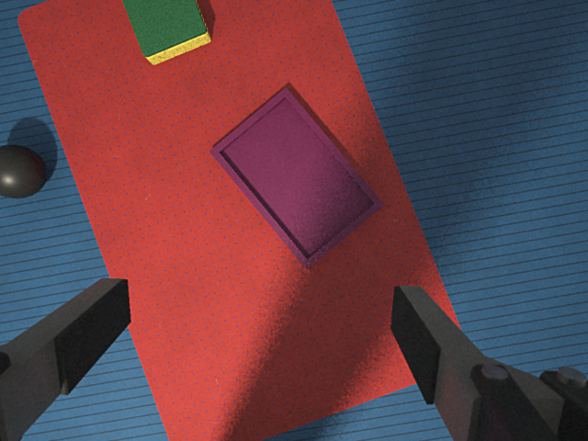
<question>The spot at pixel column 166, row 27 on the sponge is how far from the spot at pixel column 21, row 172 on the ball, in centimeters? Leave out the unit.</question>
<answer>21.5</answer>
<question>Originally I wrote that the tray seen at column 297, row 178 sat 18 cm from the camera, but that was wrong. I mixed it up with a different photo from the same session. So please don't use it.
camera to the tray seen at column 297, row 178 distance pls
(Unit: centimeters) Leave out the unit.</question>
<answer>42.2</answer>
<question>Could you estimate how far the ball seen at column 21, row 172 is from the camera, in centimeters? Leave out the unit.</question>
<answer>38.7</answer>
